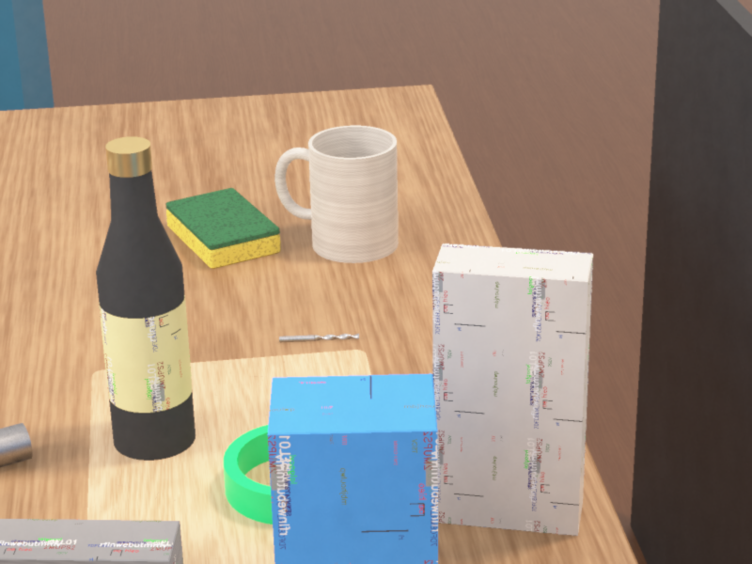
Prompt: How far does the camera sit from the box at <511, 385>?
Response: Around 43.7in

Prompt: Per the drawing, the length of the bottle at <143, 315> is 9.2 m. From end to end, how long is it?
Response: It looks closer to 9.2in, so I'd double-check that 9.2 m.

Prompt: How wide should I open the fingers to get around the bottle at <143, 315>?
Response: Around 2.3in

